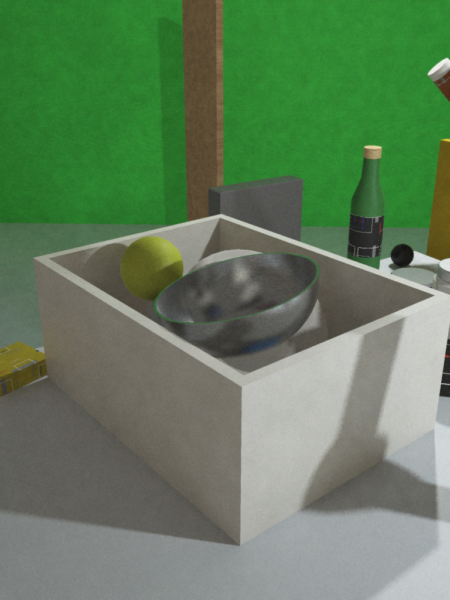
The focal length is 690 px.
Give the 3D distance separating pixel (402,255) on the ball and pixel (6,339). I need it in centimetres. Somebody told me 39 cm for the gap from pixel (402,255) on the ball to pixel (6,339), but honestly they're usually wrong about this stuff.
Measured point to point, pixel (402,255) on the ball and pixel (6,339) are 198 cm apart.
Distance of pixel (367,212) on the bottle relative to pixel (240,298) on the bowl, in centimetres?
The distance from pixel (240,298) on the bowl to pixel (367,212) on the bottle is 48.3 cm.
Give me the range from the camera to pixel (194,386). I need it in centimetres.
The depth of pixel (194,386) is 62.7 cm.
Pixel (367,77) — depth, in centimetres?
Relative to the camera, pixel (367,77) sits at a depth of 384.5 cm.
